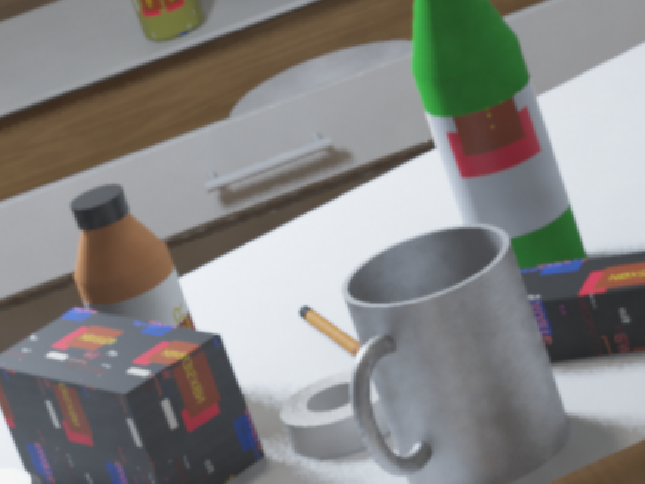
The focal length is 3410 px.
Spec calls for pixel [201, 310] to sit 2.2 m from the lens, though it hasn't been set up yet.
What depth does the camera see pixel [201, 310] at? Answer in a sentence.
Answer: The range from the camera to pixel [201, 310] is 2 m.
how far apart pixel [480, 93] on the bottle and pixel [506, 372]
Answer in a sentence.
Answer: The distance from pixel [480, 93] on the bottle to pixel [506, 372] is 0.22 m.
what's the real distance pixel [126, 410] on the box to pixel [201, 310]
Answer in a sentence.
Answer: The straight-line distance between pixel [126, 410] on the box and pixel [201, 310] is 0.28 m.
